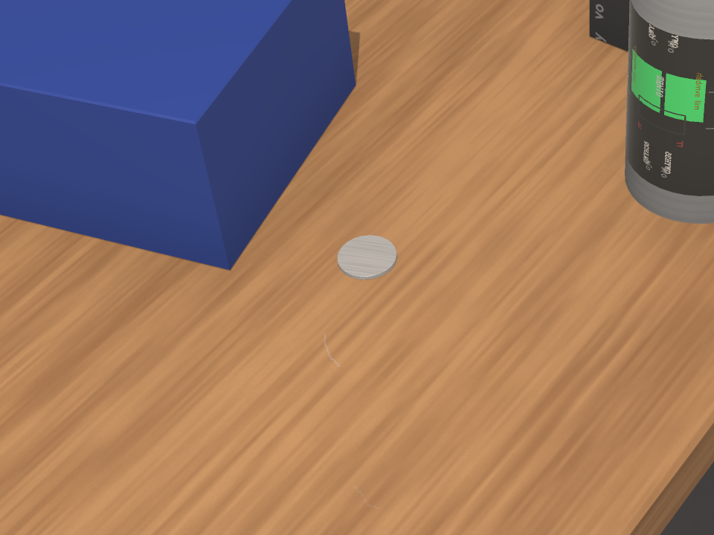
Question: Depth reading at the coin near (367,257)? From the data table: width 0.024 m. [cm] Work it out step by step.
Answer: Physical size ≈ 2.4 cm (your figure)
Opposite edges: (337, 257), (396, 257)
Size in the image = 396 − 337 = 59 px
Focal length ≈ 1430 px
Distance from the camera = focal length × physical size / size in the image = 1430 × 2.4 / 59 = 58.2 cm
